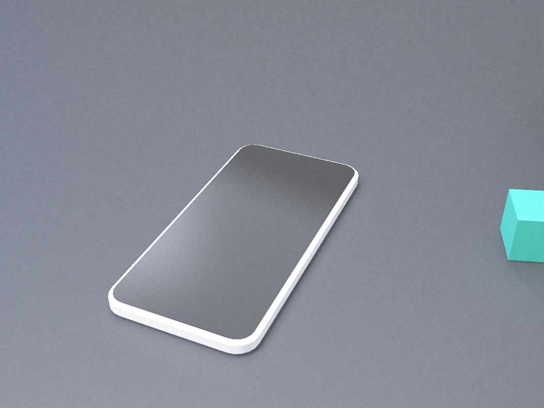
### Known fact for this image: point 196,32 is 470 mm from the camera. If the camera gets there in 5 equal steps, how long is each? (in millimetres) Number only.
94

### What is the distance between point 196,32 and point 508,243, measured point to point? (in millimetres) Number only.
263

